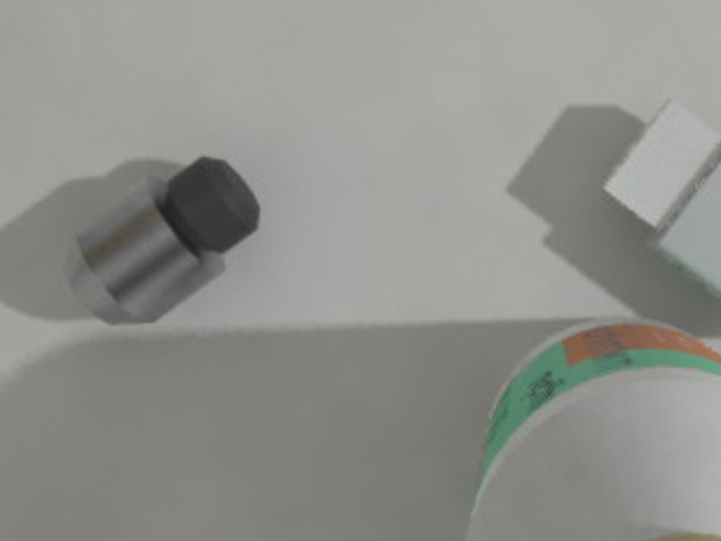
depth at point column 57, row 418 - 27 cm
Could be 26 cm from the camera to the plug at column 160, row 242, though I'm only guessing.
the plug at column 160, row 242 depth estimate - 24 cm
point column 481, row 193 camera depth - 25 cm
